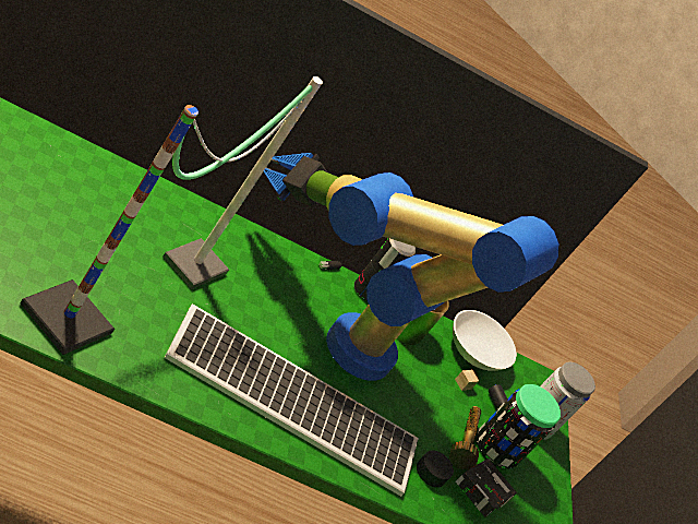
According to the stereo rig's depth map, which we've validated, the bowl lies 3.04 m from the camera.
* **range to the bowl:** 3.04 m.
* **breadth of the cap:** 0.06 m.
